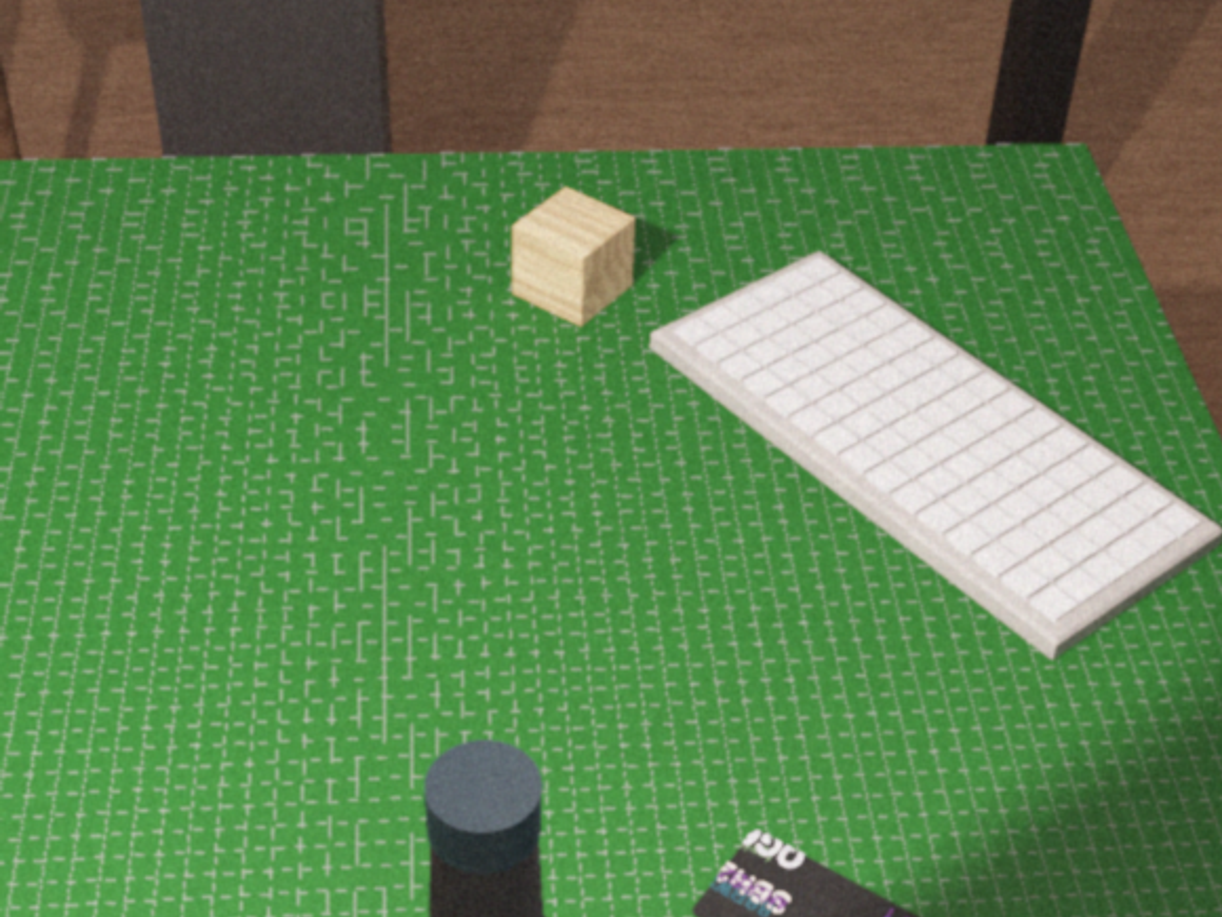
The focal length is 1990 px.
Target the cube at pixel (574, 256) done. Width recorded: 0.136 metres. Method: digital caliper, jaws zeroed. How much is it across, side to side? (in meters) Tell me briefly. In reality, the cube at pixel (574, 256) is 0.136 metres wide.
